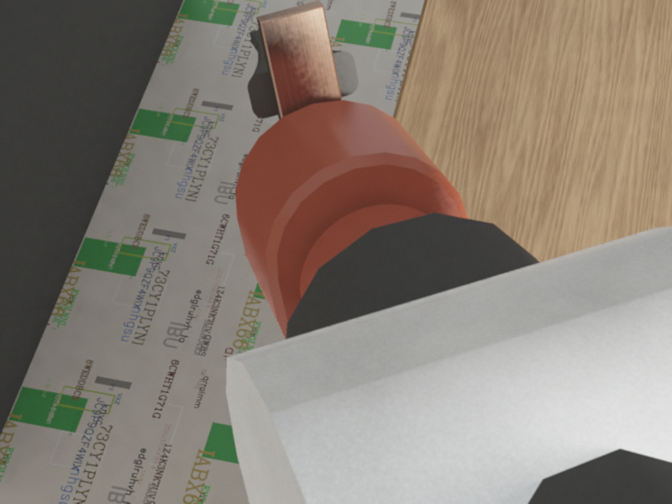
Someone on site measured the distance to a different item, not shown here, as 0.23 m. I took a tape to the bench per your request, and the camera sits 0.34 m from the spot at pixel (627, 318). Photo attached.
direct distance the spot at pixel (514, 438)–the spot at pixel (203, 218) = 1.517 m.
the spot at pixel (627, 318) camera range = 0.34 m.
